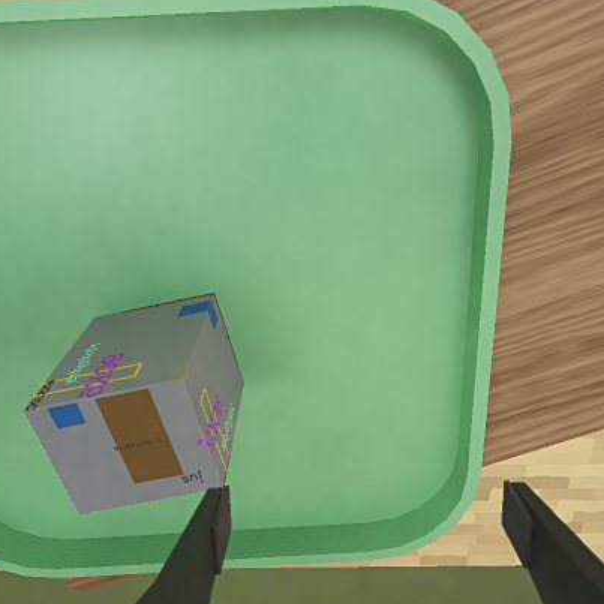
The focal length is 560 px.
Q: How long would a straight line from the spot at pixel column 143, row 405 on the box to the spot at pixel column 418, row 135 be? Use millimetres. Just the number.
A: 160
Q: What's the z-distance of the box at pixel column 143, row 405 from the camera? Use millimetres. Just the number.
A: 211
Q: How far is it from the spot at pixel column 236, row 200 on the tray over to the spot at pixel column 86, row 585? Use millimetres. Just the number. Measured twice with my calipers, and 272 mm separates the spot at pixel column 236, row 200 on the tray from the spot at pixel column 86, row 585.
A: 272
